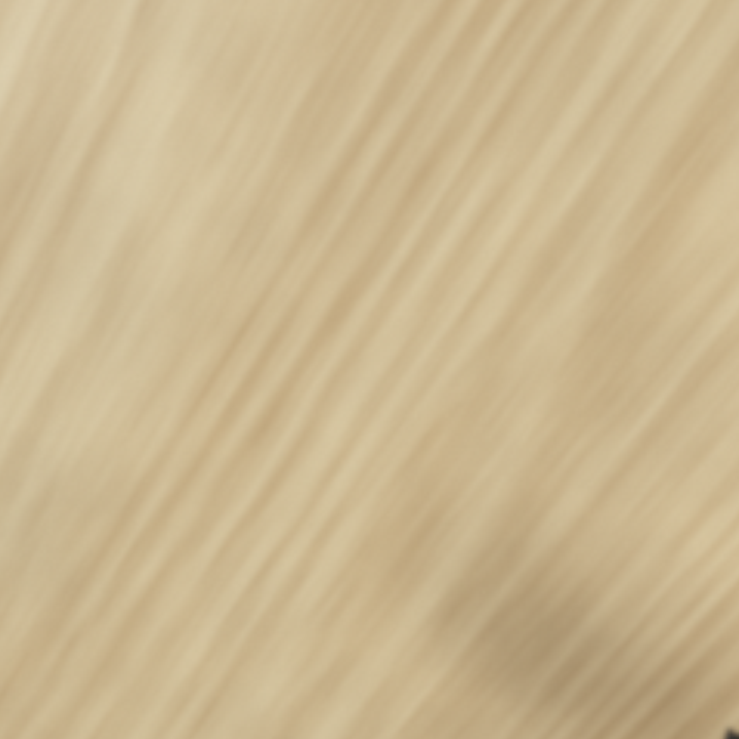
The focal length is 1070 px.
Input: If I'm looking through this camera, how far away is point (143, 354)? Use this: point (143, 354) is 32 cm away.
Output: 32 cm
